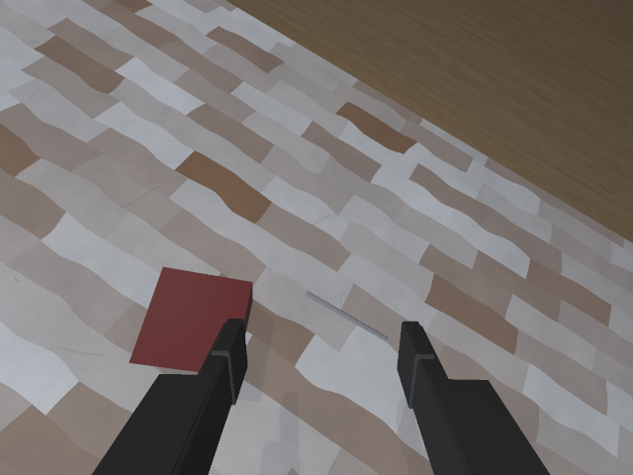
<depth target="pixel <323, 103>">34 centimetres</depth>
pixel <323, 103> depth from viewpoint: 34 centimetres
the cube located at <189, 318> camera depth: 18 centimetres
